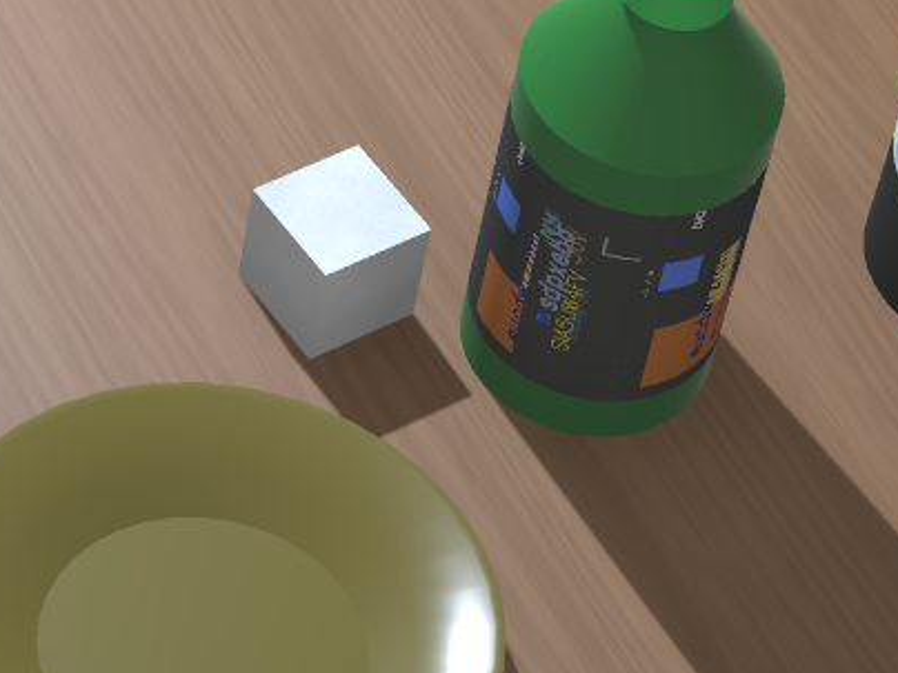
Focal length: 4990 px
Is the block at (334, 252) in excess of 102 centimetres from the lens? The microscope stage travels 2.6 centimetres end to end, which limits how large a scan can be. Yes.
